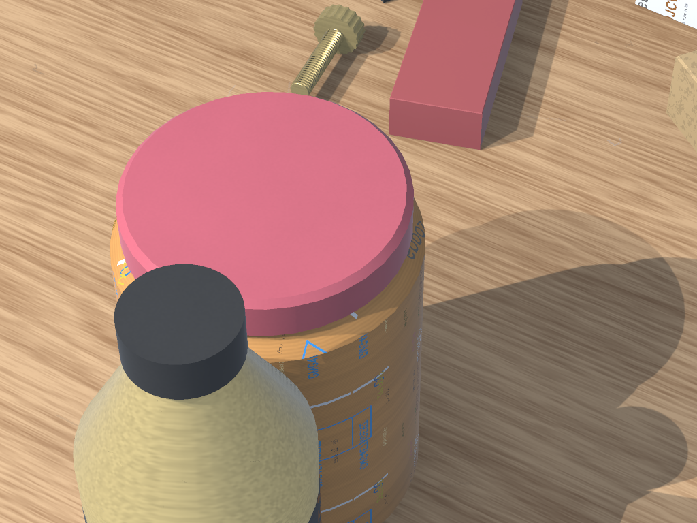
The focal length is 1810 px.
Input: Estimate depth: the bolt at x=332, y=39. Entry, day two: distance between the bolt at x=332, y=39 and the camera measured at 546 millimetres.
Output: 546 millimetres
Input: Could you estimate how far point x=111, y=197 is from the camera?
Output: 517 millimetres
